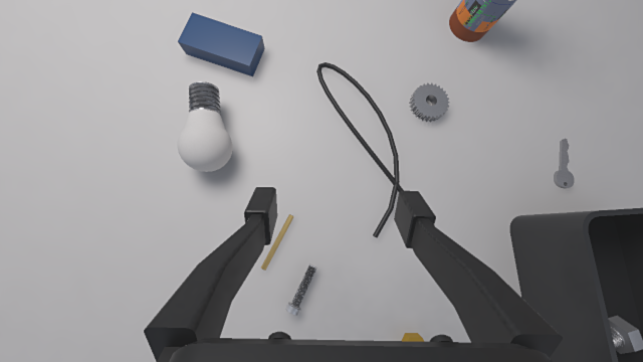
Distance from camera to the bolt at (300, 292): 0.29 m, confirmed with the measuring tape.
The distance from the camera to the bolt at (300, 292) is 0.29 m.
